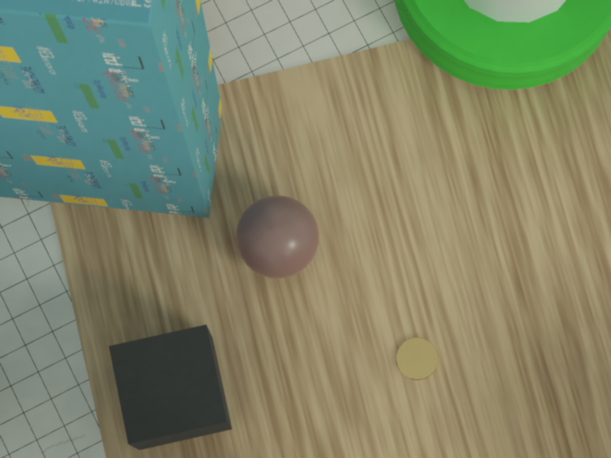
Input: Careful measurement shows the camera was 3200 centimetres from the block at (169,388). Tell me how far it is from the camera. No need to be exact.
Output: That 3200 centimetres doesn't fit this picture. I'd estimate 66 centimetres.
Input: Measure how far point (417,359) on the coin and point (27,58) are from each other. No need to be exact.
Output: 28 centimetres
